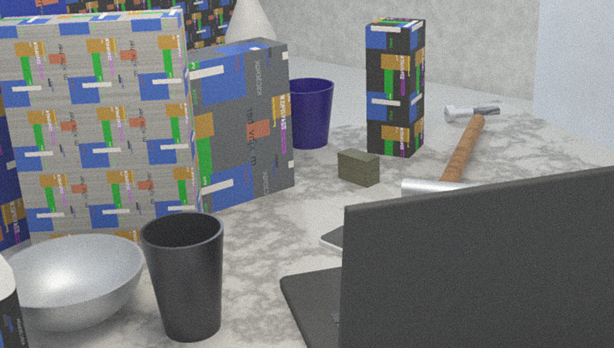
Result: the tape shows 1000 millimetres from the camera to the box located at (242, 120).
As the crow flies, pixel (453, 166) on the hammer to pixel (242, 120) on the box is 300 millimetres.
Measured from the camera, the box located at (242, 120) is 1000 millimetres away.
